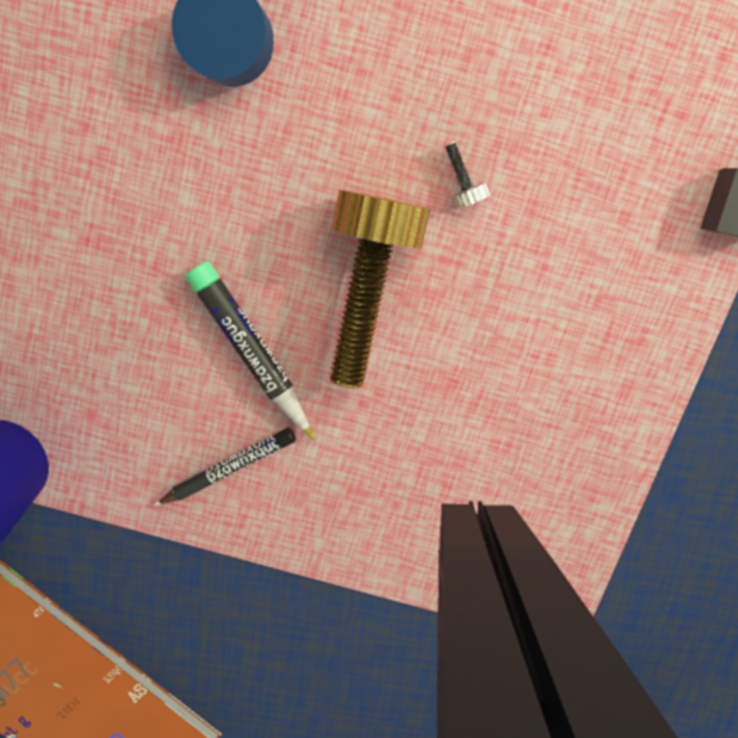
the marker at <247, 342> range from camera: 381 mm.
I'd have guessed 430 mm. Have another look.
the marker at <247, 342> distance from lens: 381 mm.
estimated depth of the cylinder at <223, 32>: 328 mm.
